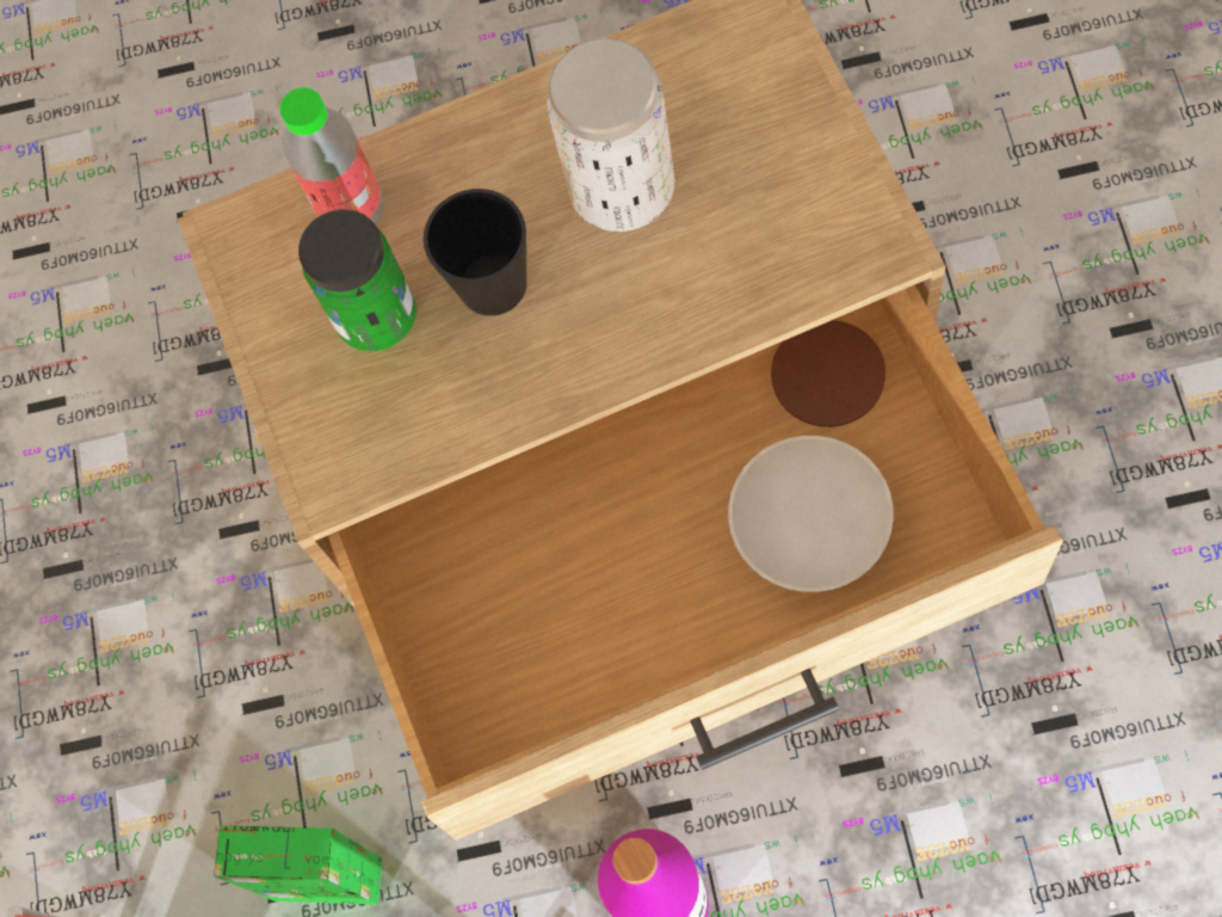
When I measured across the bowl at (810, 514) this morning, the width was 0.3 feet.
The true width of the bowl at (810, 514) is 0.3 feet.
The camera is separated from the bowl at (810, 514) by 3.4 feet.
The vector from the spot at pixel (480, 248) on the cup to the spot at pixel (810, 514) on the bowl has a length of 0.8 feet.
